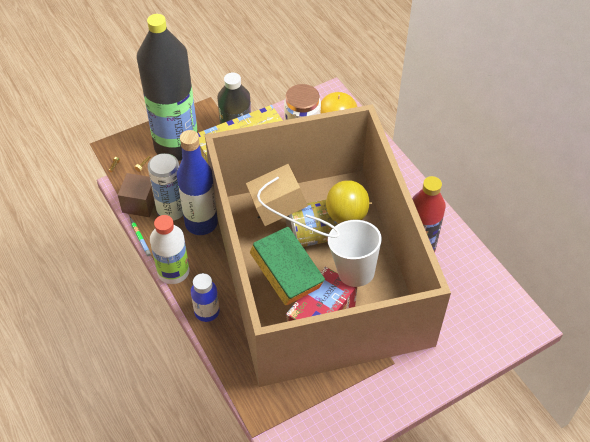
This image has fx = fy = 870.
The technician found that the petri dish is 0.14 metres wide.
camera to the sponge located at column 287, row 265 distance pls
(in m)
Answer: 1.39 metres
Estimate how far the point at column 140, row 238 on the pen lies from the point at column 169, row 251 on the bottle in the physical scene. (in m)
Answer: 0.15 metres
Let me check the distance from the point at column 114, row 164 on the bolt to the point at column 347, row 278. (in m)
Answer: 0.54 metres
